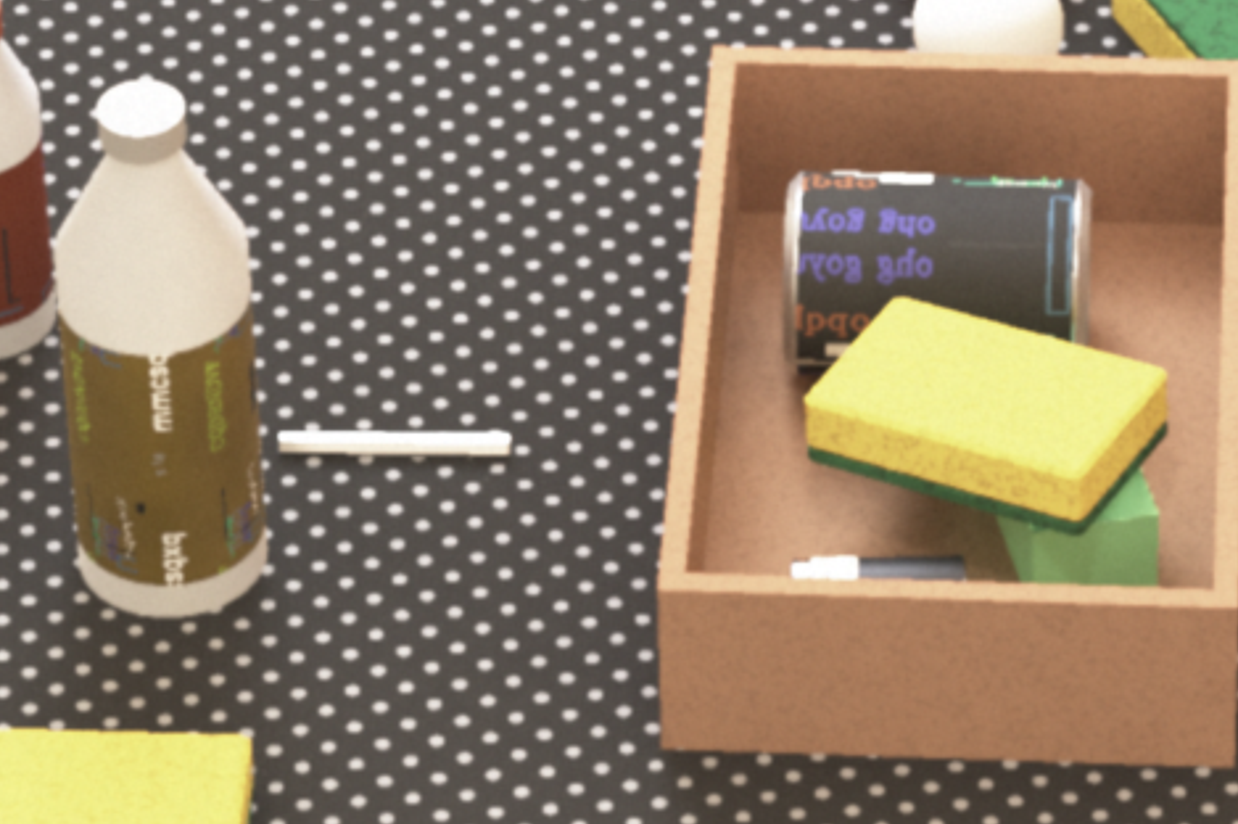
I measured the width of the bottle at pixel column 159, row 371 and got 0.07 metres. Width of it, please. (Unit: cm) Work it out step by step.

True size ≈ 7.0 cm (your figure)
There's nothing to calculate: the width is 7.0 cm.
